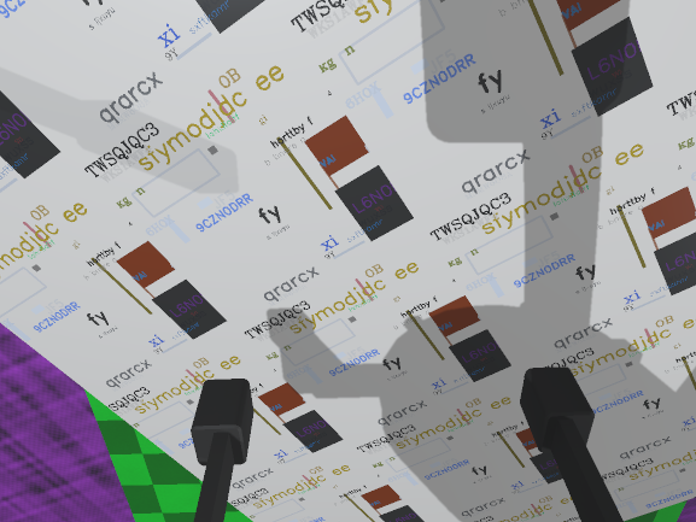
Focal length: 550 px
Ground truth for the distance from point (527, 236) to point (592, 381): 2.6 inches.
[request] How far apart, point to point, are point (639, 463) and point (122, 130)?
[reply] It comes to 8.5 inches.
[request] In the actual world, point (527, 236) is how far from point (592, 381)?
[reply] I'll go with the given 2.6 inches.
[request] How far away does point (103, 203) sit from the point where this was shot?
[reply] It's 5.9 inches away.
